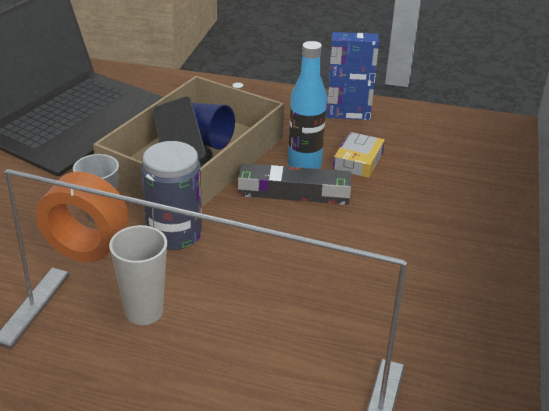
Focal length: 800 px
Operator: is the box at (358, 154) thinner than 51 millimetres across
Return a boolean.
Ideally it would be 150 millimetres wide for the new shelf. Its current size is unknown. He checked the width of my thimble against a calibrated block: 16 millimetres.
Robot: false
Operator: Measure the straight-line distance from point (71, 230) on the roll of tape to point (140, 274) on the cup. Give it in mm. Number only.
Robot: 178
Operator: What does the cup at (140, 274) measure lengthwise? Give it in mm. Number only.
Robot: 120
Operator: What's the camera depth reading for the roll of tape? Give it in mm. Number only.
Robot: 1064
